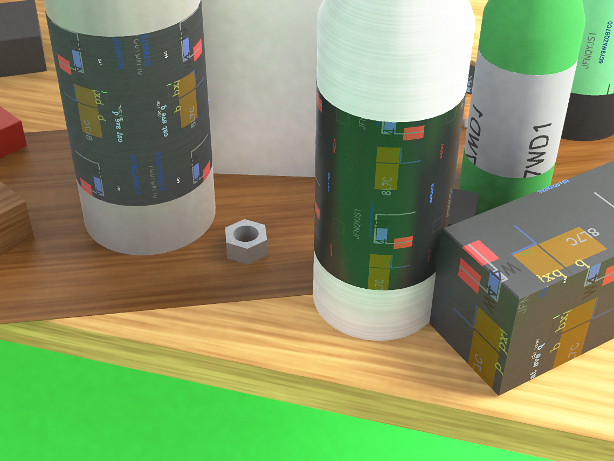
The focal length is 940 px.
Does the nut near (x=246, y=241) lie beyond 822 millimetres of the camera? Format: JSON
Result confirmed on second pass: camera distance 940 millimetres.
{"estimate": true}

